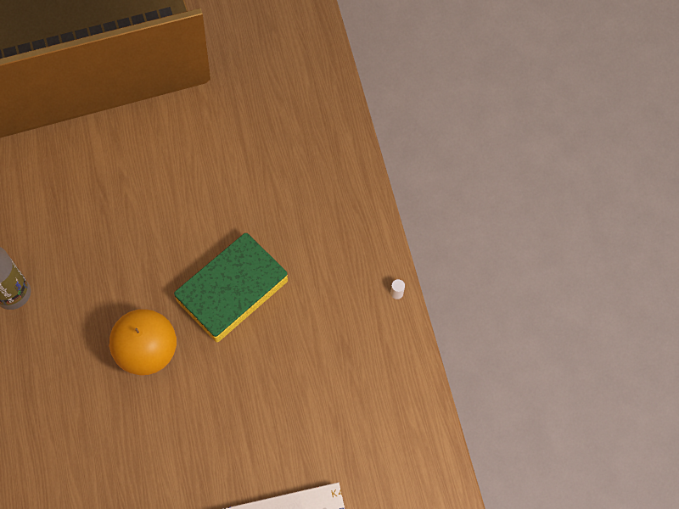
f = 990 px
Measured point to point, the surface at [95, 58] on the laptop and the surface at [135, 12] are 8.7in apart.
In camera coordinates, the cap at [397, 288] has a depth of 45.8in.
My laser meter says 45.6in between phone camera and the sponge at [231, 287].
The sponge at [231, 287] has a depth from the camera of 45.6in.
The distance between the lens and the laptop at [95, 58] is 44.6in.
